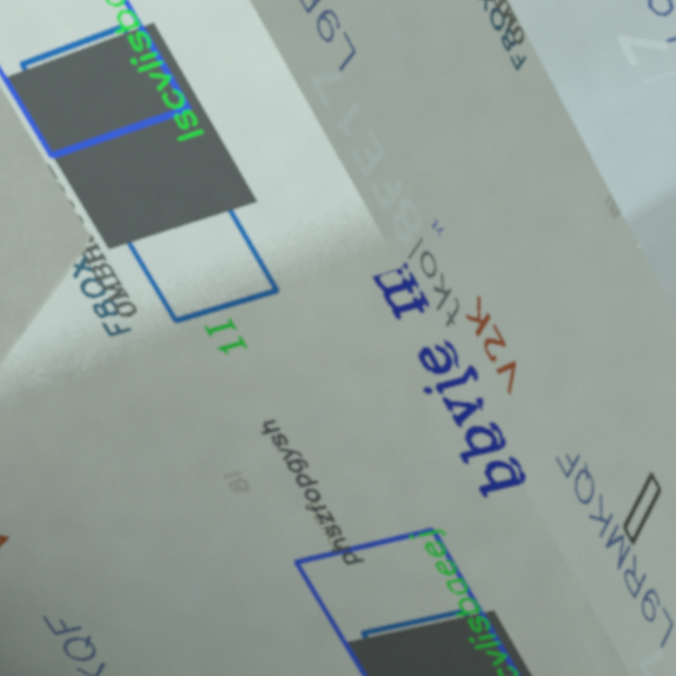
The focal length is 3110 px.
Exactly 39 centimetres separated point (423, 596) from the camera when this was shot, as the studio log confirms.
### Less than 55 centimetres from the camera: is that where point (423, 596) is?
Yes.

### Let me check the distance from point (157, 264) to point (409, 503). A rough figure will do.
Around 4 centimetres.

